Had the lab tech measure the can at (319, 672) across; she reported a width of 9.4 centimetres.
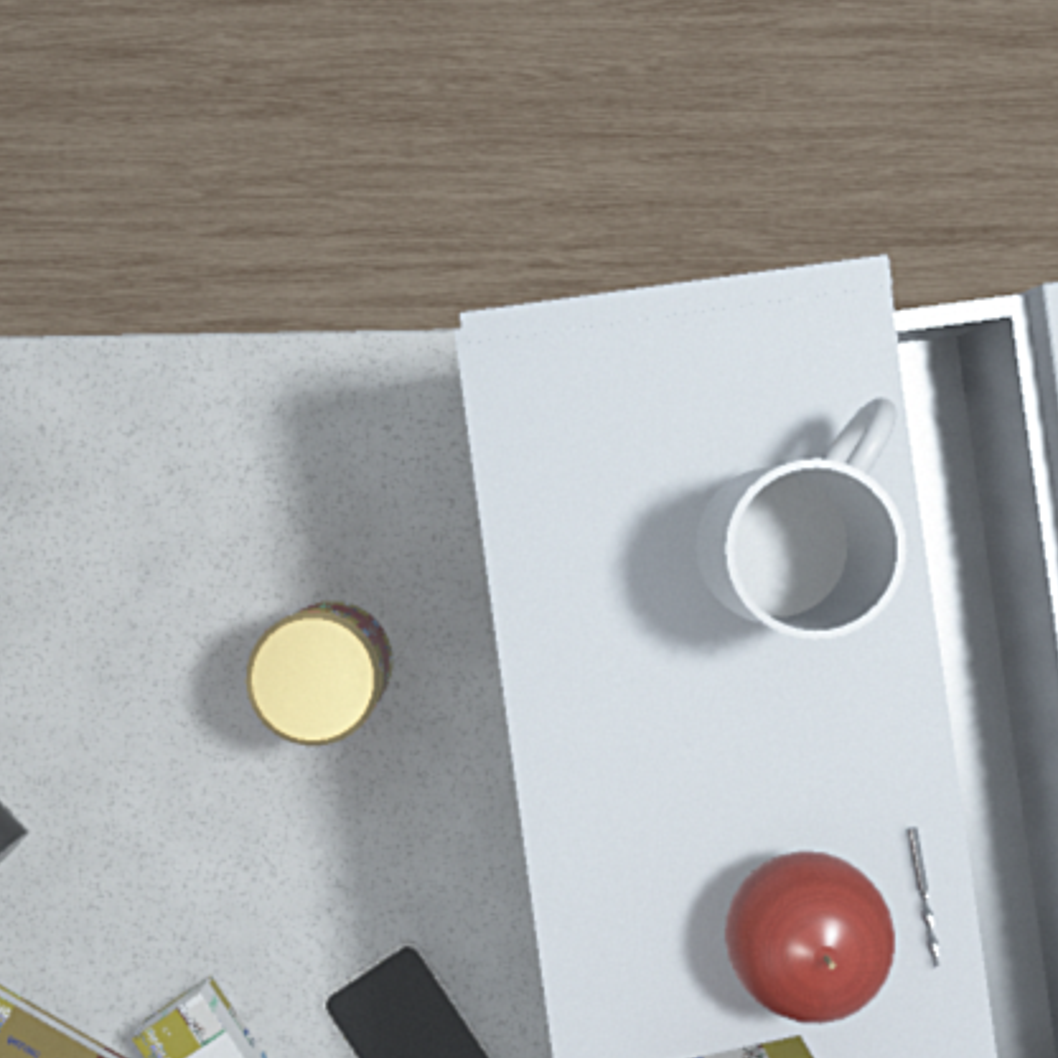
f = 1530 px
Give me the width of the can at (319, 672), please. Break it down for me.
Real span ≈ 9.4 cm (as stated)
No estimate is needed, so the answer is 9.4 cm.
